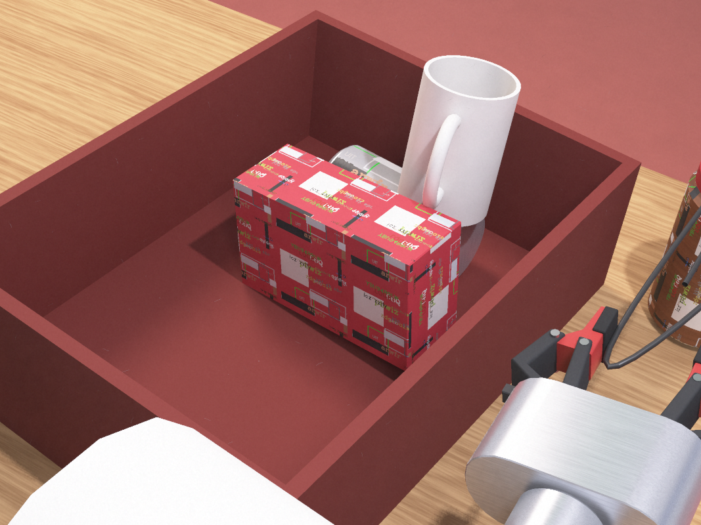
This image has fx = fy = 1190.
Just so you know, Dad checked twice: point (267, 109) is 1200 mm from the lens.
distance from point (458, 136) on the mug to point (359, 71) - 233 mm
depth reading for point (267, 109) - 1200 mm
